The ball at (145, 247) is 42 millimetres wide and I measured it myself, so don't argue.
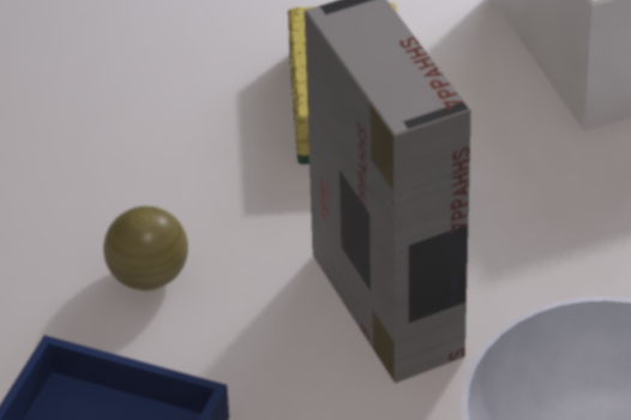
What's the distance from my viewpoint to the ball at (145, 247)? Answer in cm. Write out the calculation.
Real size = 4.2 cm (your figure)
Opposite edges: (103, 247), (187, 247)
Apparent size = 187 - 103 = 84 px
Focal length ≈ 2440 px
Depth = focal length · real size / apparent size = 2440 · 4.2 / 84 = 122.0 cm
